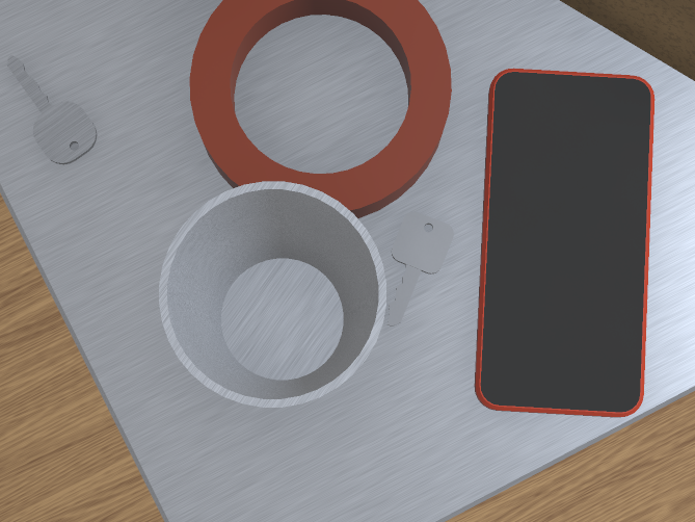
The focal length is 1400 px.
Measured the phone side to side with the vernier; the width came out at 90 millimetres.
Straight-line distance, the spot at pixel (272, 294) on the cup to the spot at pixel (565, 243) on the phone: 160 millimetres.
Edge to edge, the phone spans 90 millimetres.
